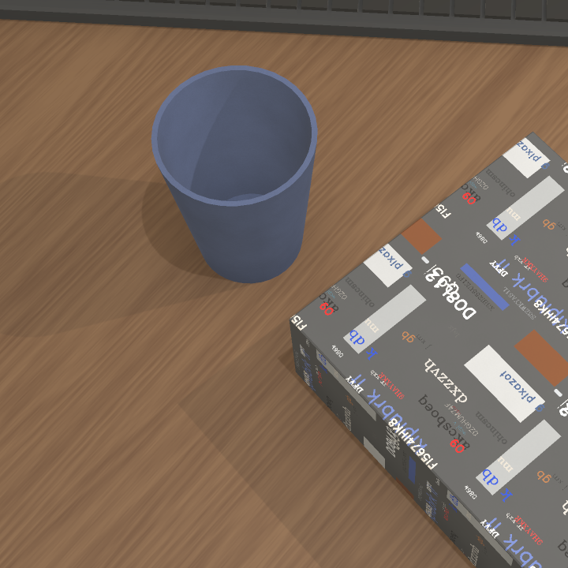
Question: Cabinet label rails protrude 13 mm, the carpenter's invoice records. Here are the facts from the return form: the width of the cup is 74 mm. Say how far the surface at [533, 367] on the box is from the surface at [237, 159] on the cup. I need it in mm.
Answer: Straight-line distance, the surface at [533, 367] on the box to the surface at [237, 159] on the cup: 200 mm.

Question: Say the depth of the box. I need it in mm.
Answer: The distance between the lens and the box is 714 mm.

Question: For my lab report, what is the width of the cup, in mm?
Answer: In reality, the cup is 74 mm wide.

